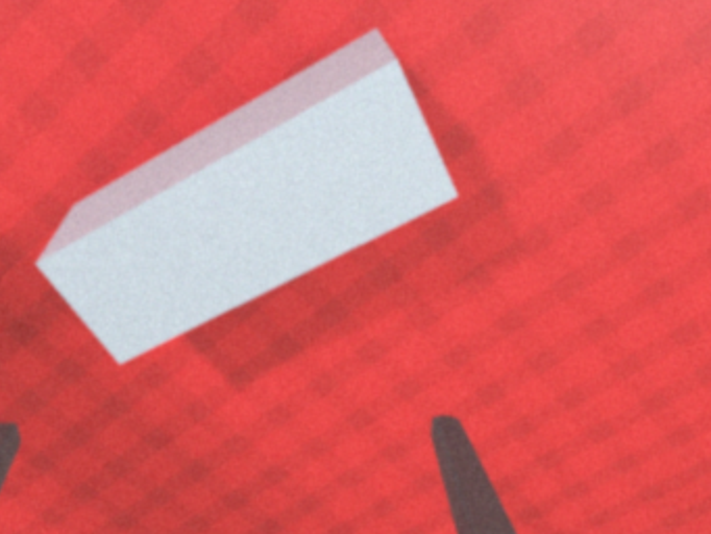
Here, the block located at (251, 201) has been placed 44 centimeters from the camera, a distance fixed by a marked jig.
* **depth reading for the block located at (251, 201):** 44 centimeters.
